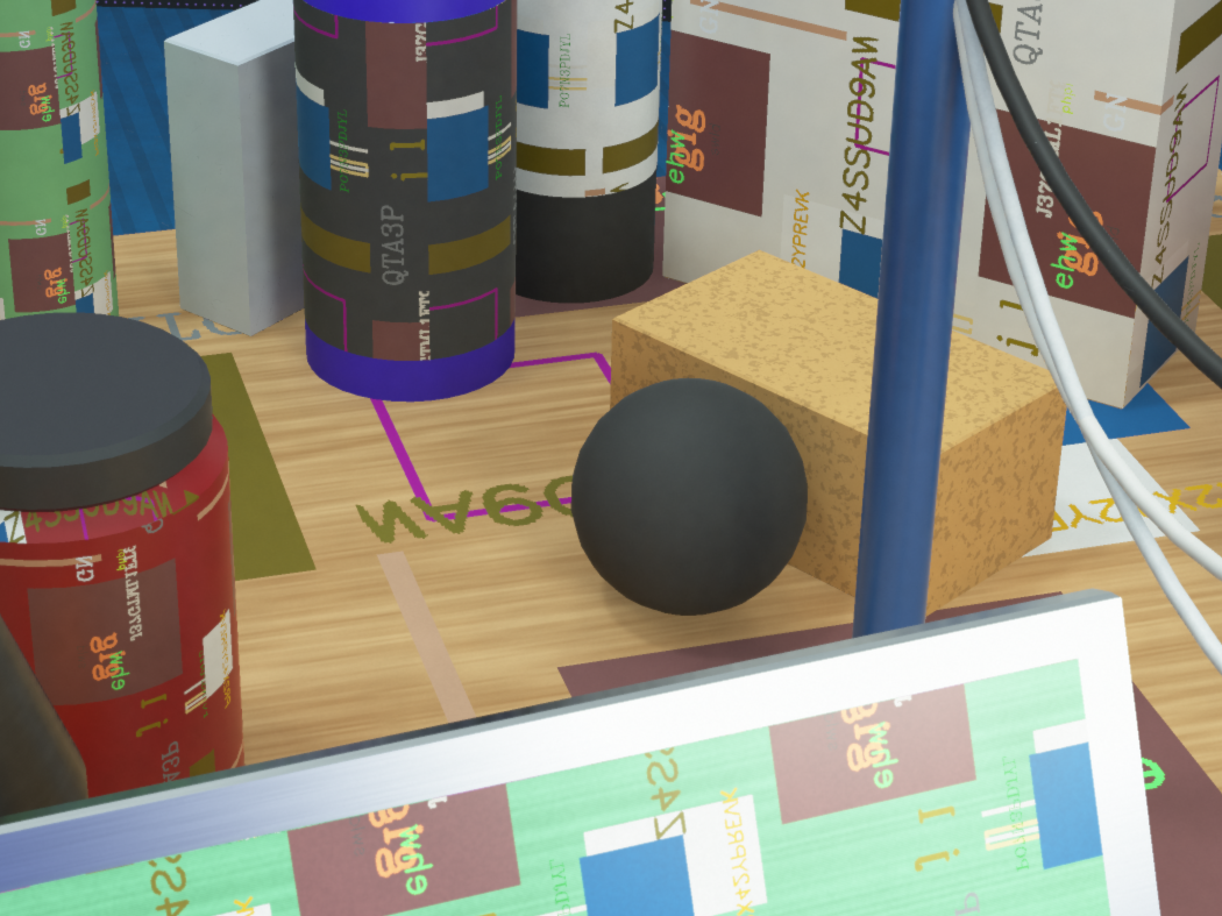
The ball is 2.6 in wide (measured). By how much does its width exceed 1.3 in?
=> 1.3 in
